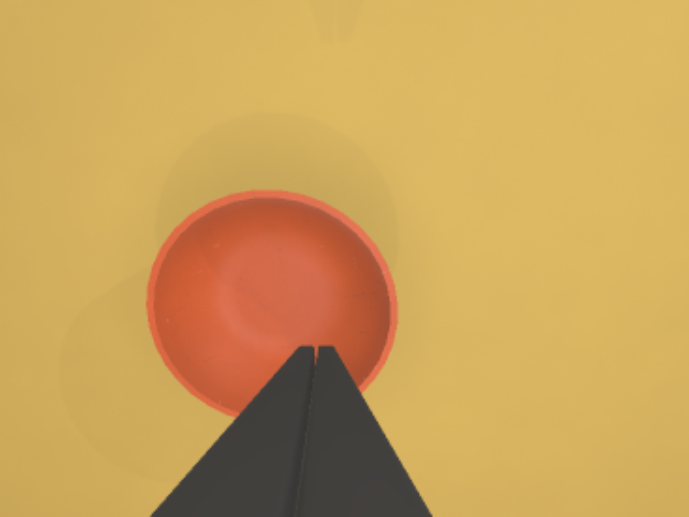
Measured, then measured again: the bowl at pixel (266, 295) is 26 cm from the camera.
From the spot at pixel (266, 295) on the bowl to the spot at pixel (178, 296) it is 4.2 cm.
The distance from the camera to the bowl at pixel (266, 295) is 26 cm.
